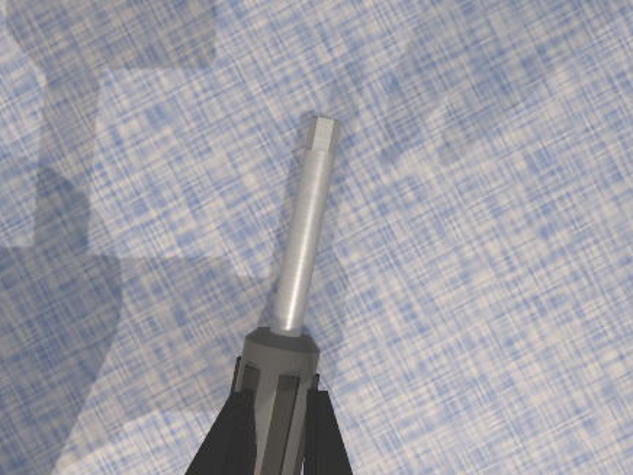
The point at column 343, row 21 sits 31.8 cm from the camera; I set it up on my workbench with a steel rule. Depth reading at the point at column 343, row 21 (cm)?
31.8 cm
